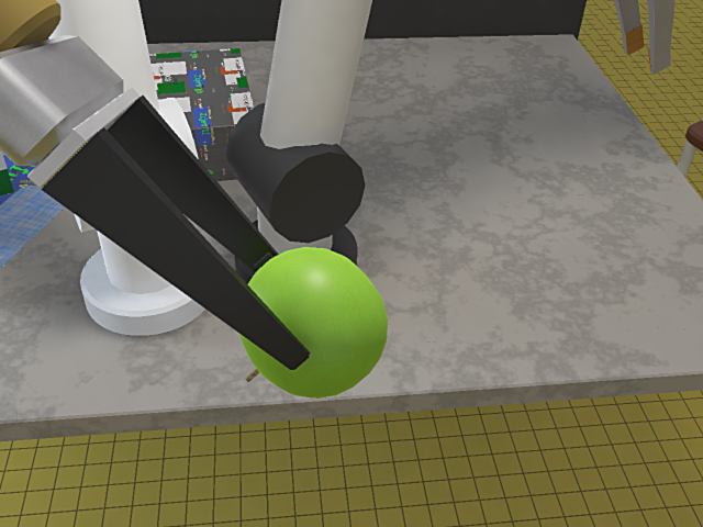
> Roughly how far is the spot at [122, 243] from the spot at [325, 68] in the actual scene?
I'd say 442 millimeters.
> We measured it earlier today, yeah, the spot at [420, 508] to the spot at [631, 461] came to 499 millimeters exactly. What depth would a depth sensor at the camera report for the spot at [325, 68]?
It's 741 millimeters away.
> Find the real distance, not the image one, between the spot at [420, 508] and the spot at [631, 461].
499 millimeters
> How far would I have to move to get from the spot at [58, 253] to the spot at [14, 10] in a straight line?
It comes to 709 millimeters.
